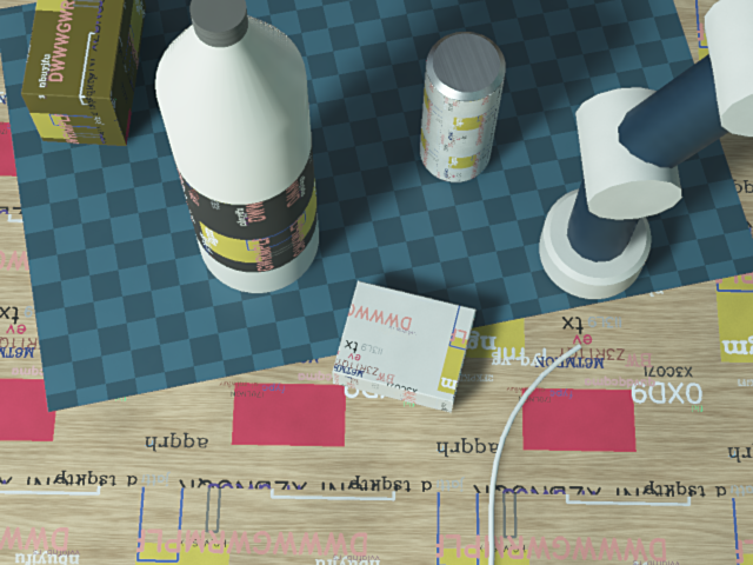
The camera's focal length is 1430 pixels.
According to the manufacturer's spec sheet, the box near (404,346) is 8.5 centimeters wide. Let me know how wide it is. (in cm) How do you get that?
Real span = 8.5 cm (your figure)
So the width is 8.5 cm.
